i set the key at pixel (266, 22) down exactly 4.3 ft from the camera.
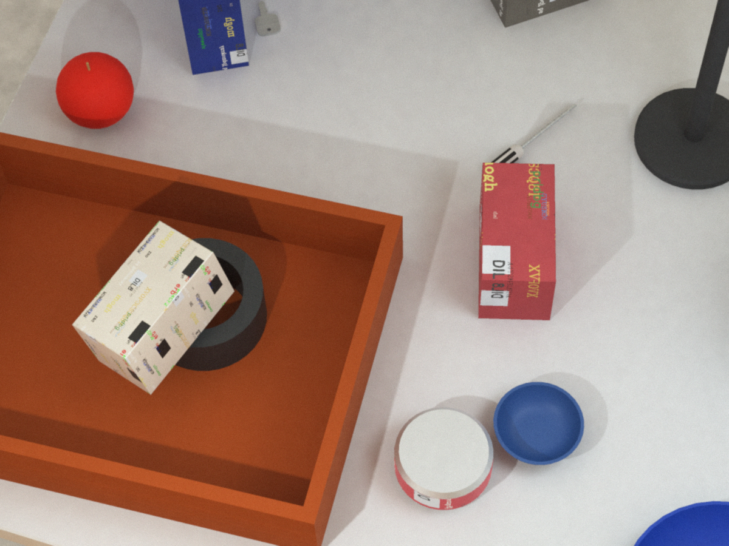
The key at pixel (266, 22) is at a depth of 4.3 ft.
